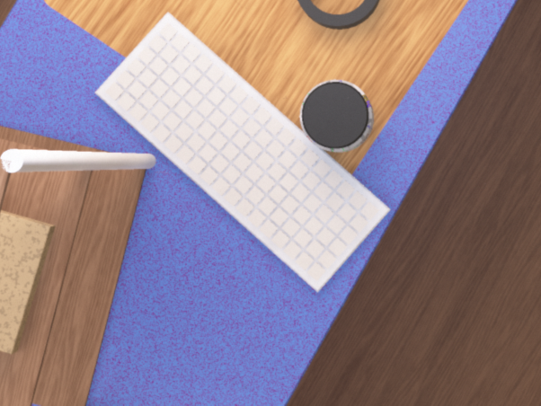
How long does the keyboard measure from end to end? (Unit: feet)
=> 1.2 ft
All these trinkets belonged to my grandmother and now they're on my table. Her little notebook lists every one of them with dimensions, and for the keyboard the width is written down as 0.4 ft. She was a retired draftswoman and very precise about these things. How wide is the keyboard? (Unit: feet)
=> 0.4 ft
